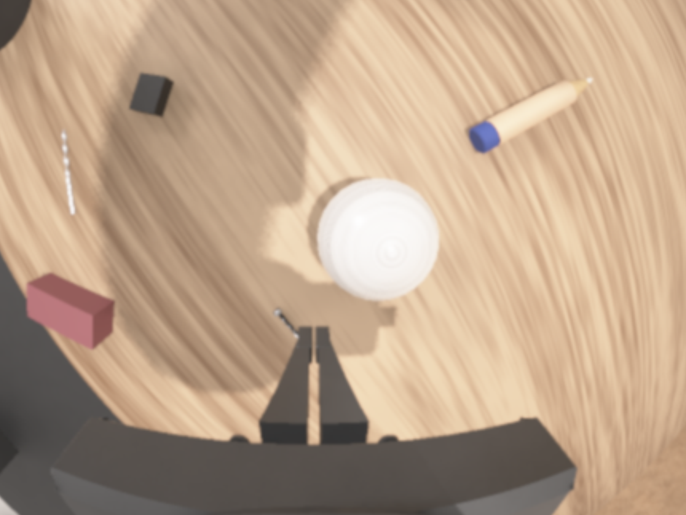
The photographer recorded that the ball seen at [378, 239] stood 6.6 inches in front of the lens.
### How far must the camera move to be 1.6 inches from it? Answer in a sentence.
That would be 5 inches.

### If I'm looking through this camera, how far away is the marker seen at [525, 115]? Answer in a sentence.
That's 8.3 inches.

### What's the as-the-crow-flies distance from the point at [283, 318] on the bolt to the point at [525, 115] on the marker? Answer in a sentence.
I get 9.6 inches.

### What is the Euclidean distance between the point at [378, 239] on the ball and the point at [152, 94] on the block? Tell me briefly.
Straight line: 7.3 inches.

